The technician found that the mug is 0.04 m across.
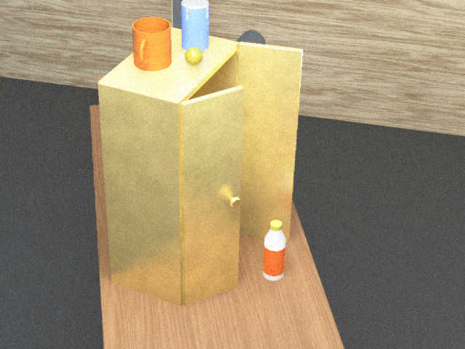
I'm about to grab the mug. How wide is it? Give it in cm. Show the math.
Real size = 4.0 cm (from the question)
No estimate is needed, so the answer is 4.0 cm.
